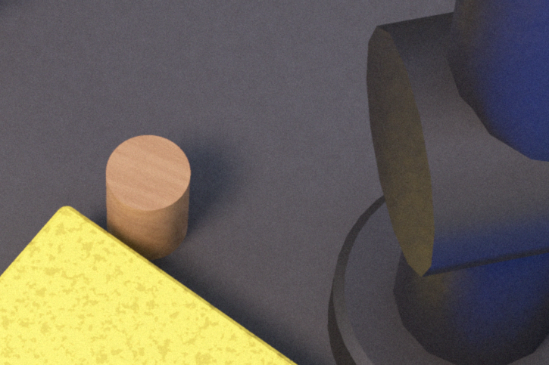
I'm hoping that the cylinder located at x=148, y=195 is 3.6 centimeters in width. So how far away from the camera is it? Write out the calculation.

Physical size ≈ 3.1 cm
Edges: (107, 197), (188, 197)
Size in pixels = 188 − 107 = 81 px
Focal length ≈ 2410 px
Distance from the camera = focal length × physical size ÷ size in pixels = 2410 × 3.1 ÷ 81 = 92.2 cm
